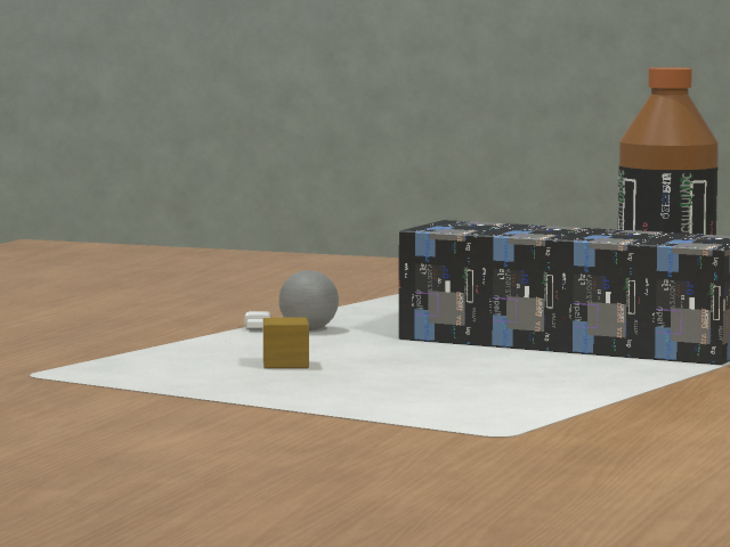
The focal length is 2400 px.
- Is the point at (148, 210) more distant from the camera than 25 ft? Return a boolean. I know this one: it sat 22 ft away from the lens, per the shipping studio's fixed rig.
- false
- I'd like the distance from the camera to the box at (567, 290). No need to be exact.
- approx. 7 ft
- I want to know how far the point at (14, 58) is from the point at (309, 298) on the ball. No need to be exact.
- approx. 15 ft
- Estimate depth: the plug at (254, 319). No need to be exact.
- approx. 7 ft
